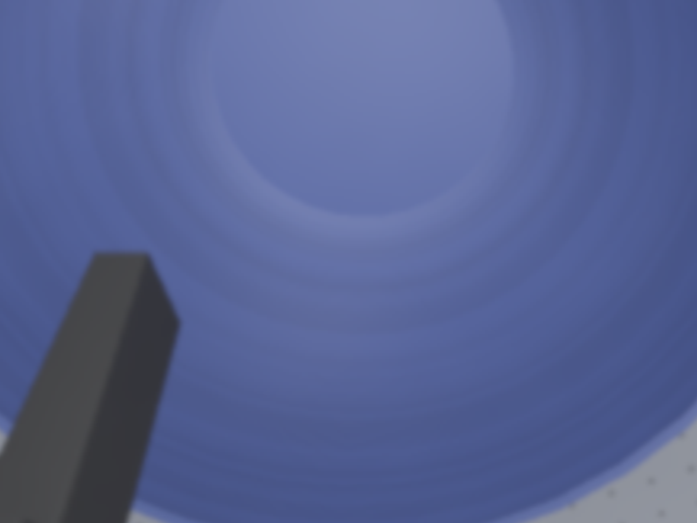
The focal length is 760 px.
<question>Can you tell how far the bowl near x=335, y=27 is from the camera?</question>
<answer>about 190 mm</answer>
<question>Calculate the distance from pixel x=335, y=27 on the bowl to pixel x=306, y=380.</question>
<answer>about 90 mm</answer>
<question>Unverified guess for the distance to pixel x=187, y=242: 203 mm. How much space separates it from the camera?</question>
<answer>about 204 mm</answer>
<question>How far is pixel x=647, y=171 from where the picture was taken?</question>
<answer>about 176 mm</answer>
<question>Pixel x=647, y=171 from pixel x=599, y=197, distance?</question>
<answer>about 14 mm</answer>
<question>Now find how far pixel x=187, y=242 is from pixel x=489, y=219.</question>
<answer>about 79 mm</answer>
